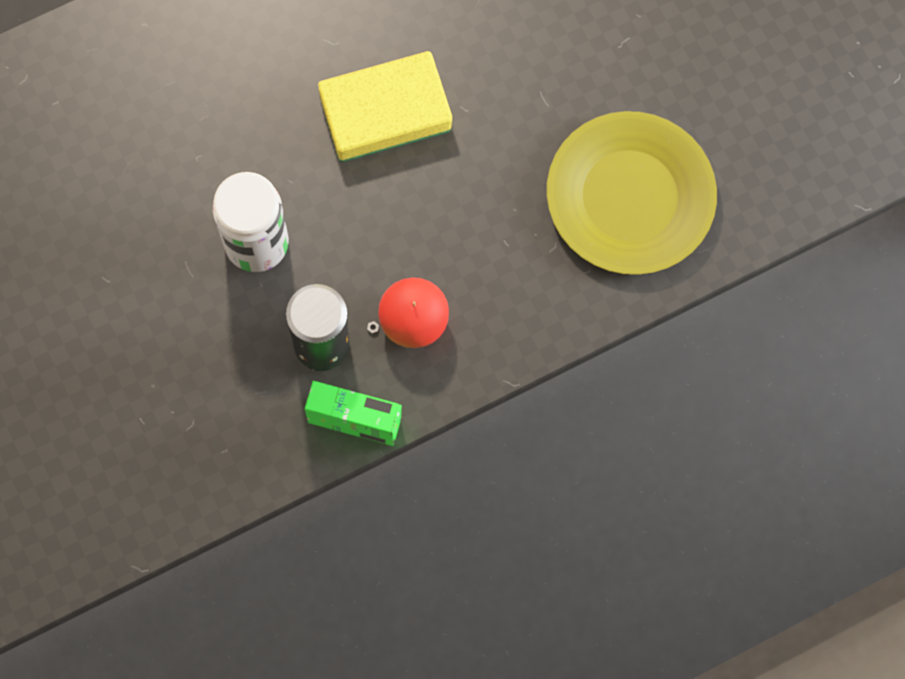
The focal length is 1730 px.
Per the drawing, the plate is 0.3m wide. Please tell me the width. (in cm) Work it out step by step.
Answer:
True size = 30.0 cm, as given
So the width is 30.0 cm.
